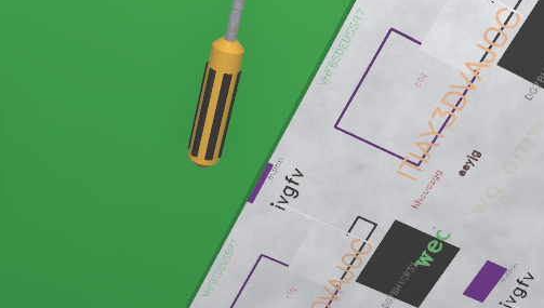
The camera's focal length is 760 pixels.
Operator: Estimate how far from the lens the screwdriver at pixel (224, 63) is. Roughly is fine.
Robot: around 25cm
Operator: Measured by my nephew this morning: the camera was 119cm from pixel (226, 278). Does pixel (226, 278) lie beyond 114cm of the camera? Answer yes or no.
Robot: yes
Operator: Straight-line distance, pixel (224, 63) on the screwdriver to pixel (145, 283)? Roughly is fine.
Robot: around 11cm
